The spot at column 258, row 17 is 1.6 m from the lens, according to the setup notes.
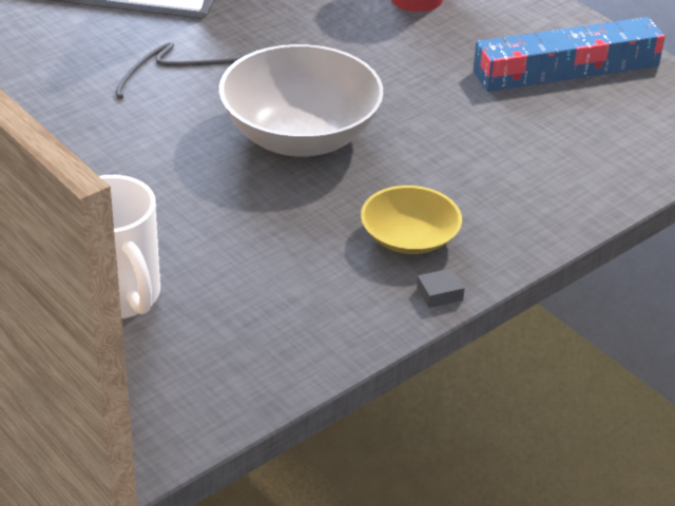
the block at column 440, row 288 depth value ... 1.245 m
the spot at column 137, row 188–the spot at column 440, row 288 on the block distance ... 0.269 m
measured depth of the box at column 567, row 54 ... 1.502 m
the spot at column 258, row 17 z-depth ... 1.6 m
